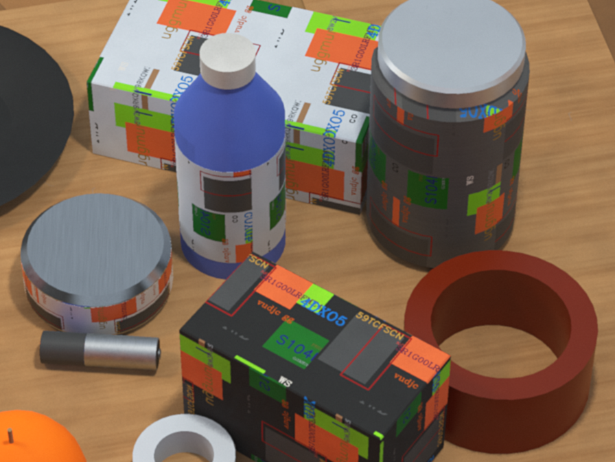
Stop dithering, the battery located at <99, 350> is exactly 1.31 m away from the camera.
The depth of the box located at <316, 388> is 1.21 m.
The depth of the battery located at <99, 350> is 1.31 m.
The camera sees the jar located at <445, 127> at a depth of 1.28 m.
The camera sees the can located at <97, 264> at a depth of 1.33 m.
